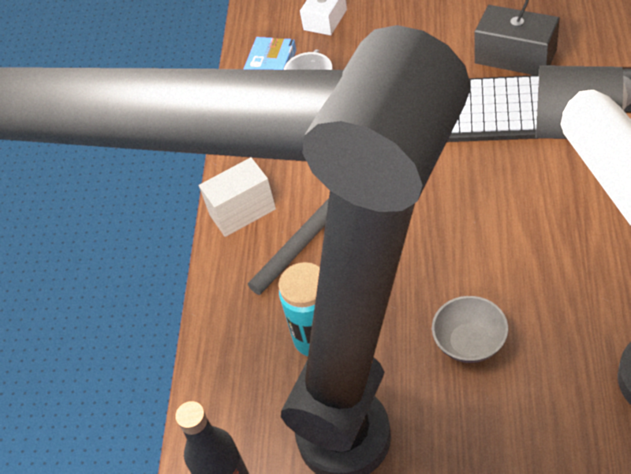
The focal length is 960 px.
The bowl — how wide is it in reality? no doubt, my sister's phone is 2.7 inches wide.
3.9 inches
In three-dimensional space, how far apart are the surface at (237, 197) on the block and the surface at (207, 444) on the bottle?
18.1 inches
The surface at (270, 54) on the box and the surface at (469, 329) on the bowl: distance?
24.9 inches
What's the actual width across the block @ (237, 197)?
3.9 inches
